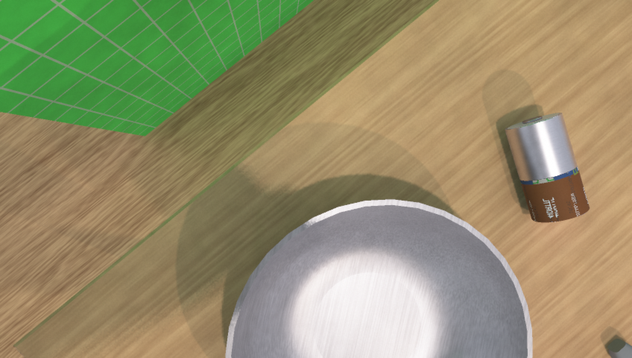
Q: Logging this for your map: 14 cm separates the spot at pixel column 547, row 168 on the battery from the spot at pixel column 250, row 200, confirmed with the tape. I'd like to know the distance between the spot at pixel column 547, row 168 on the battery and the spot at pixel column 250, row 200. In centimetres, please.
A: 14 cm
